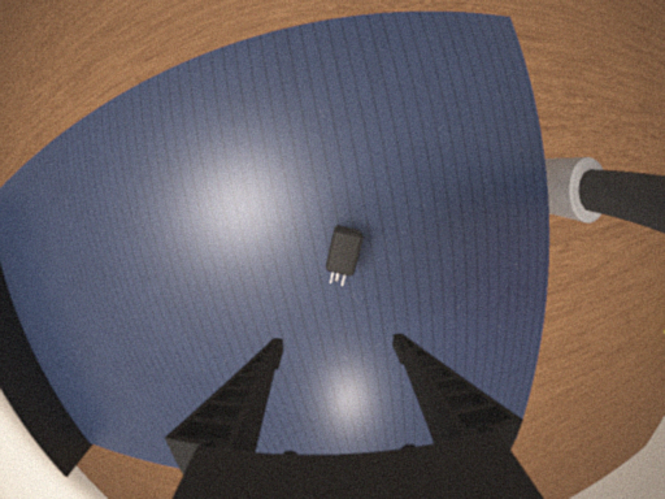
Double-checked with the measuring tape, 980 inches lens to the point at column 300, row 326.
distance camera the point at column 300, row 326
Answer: I think there's been a mix-up: it looks like 13.9 inches, not 980 inches.
